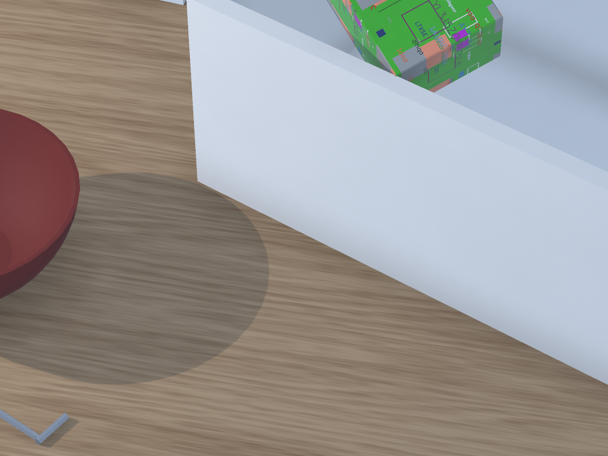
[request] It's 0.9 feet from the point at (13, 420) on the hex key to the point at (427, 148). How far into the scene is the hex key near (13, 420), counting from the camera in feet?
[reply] 4.5
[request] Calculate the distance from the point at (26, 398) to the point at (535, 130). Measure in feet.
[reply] 1.2
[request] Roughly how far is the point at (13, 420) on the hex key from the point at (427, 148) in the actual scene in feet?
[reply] 0.9
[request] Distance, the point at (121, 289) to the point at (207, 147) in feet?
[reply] 0.3
